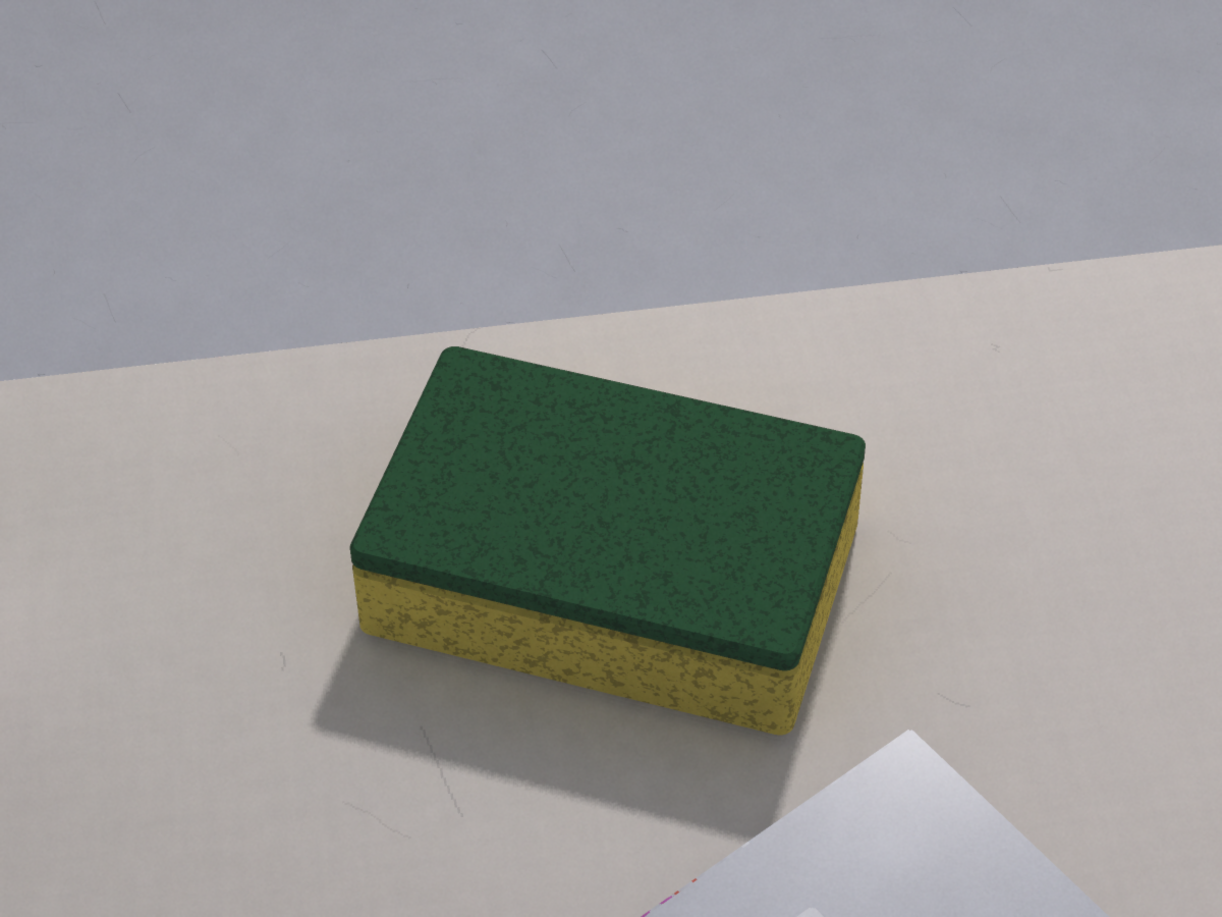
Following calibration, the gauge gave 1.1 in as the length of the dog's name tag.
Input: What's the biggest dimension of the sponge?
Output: 4.2 in
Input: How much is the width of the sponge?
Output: 2.9 in
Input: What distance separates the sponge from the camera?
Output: 23.4 in
